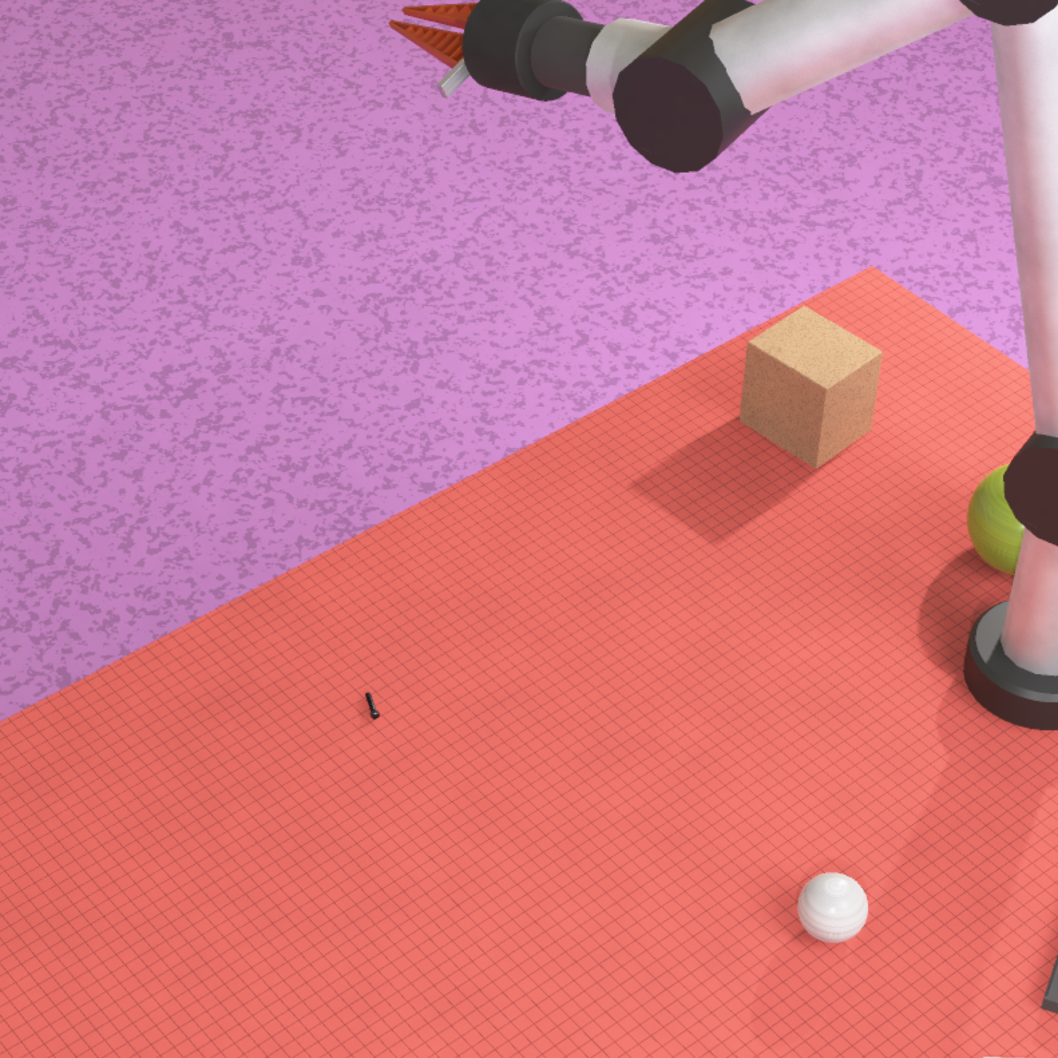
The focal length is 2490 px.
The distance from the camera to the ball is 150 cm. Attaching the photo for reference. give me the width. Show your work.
Distance from the camera = 150.0 cm (from the question)
Edges: (797, 907), (867, 907)
Apparent size = 867 - 797 = 70 px
Physical size = distance from the camera · apparent size / focal length = 150.0 · 70 / 2490 = 4.2 cm
